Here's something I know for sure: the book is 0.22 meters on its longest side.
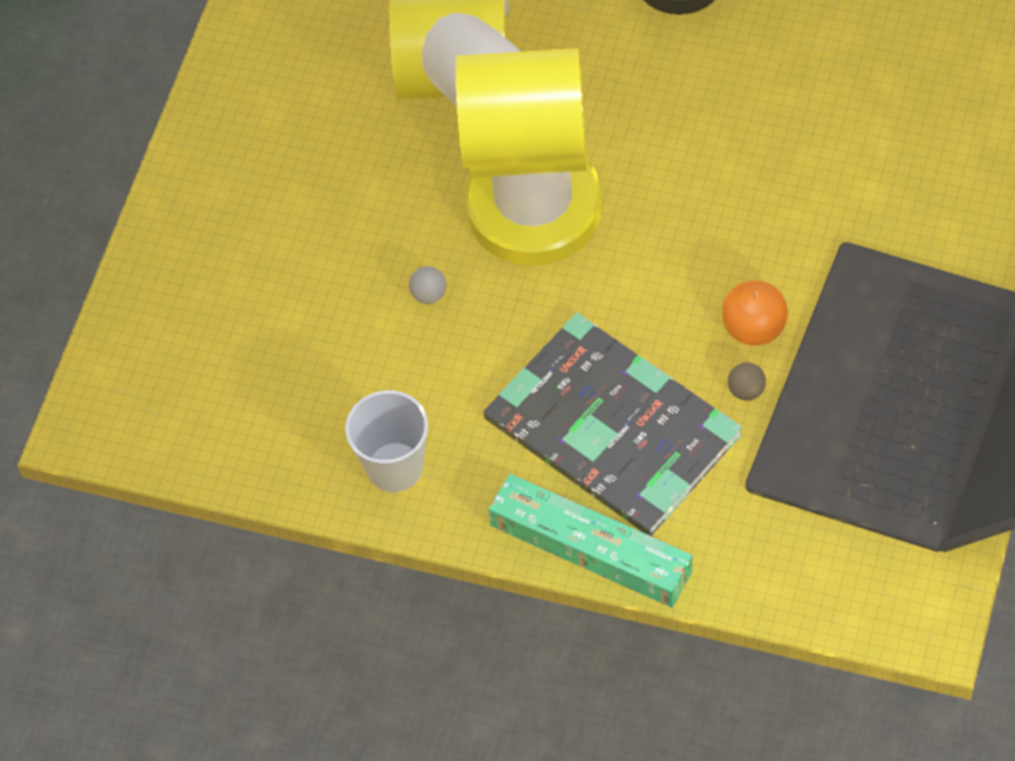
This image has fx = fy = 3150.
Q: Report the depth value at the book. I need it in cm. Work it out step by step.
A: True size ≈ 22.0 cm (from the question)
Edges: (529, 363), (698, 483)
Size in the image = √((698 − 529)² + (483 − 363)²) = 207 px
Distance from the camera = focal length × true size / size in the image = 3150 × 22.0 / 207 = 334.8 cm
